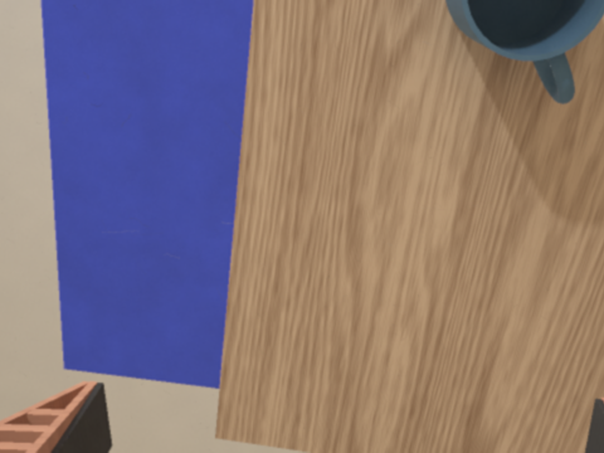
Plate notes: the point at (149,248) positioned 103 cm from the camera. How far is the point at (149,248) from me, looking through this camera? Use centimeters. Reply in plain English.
Seen from the camera, the point at (149,248) lies at a depth of 103 cm.
